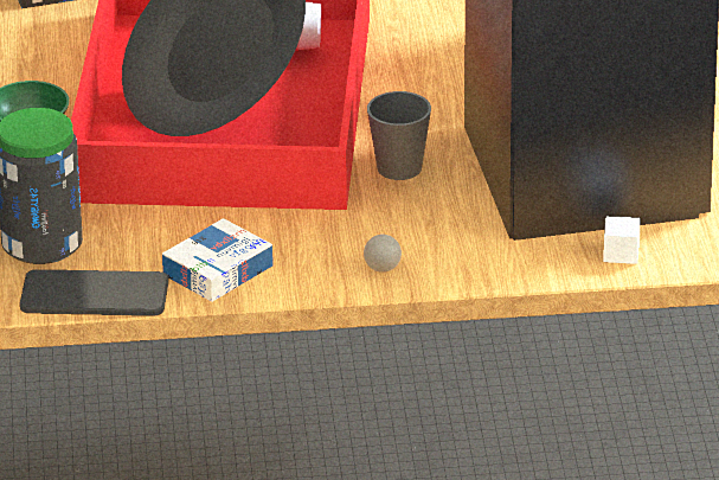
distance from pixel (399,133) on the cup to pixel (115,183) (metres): 0.31
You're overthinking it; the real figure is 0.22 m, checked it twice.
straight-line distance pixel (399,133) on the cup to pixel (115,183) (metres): 0.22
